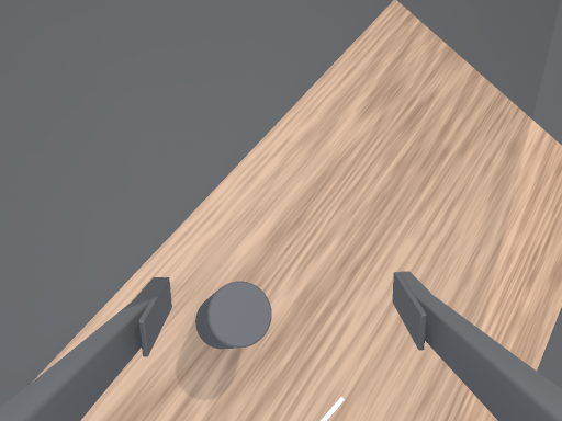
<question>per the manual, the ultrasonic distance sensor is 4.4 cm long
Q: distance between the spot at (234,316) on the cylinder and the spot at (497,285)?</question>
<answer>About 26 cm</answer>
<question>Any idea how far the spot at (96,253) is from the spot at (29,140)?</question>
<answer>About 9.5 cm</answer>
